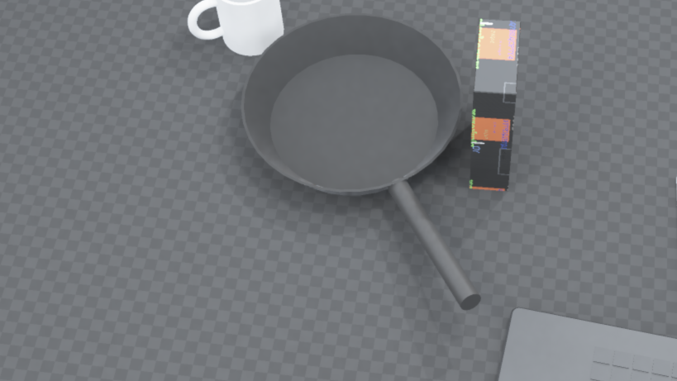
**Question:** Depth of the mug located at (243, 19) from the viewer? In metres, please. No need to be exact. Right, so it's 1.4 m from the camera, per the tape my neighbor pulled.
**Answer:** 1.4 m

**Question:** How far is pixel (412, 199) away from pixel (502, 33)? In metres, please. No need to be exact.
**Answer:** 0.2 m

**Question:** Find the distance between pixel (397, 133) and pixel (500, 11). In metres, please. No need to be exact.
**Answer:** 0.2 m

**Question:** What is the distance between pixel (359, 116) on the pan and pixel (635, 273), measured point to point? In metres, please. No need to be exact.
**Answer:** 0.3 m

